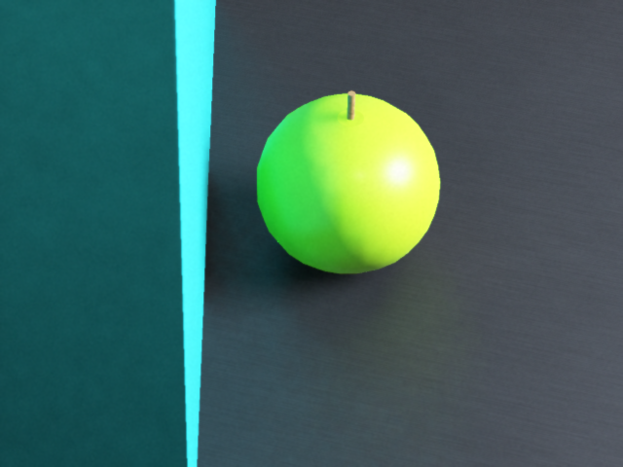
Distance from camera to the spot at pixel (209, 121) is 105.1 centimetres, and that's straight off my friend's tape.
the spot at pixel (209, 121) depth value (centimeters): 105.1
